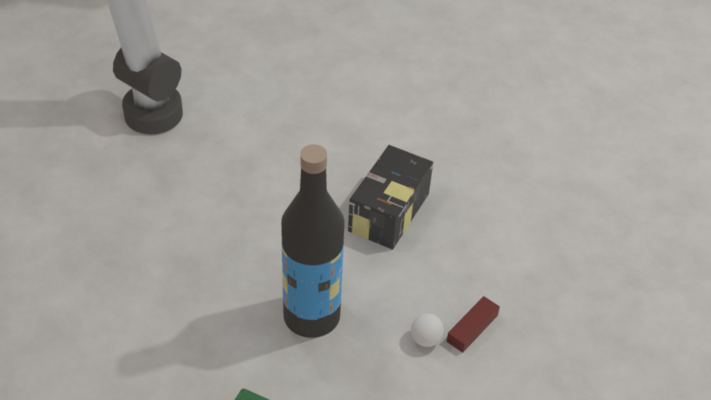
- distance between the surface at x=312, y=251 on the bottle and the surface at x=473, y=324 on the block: 0.26m.
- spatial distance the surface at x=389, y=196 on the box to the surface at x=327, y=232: 0.24m.
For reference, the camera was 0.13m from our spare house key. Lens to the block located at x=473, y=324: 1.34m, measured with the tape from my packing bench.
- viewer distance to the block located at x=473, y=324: 1.34m.
